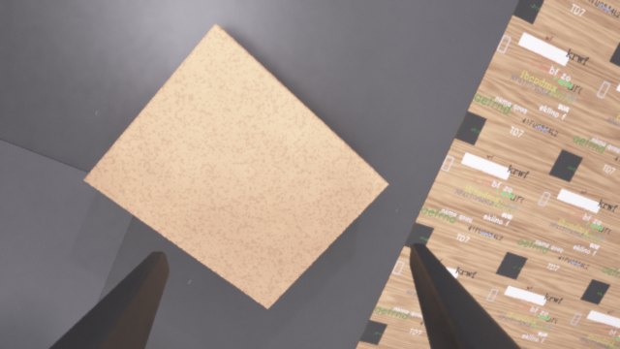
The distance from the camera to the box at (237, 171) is 22 cm.
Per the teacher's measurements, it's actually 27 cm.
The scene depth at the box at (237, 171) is 27 cm.
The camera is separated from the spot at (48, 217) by 32 cm.
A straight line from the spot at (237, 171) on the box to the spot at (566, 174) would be 128 cm long.
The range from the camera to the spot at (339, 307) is 38 cm.
